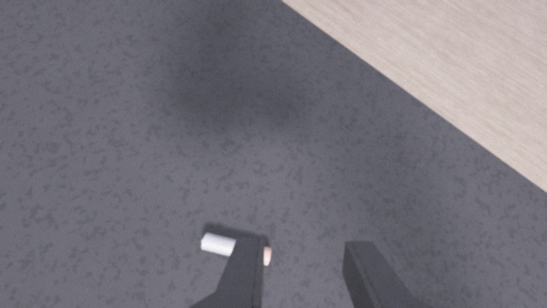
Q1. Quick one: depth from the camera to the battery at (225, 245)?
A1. The battery at (225, 245) sits about 160 millimeters away.

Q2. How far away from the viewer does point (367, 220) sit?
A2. About 186 millimeters from the camera.

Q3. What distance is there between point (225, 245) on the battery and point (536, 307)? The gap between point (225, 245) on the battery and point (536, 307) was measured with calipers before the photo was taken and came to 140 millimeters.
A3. The answer is 140 millimeters.

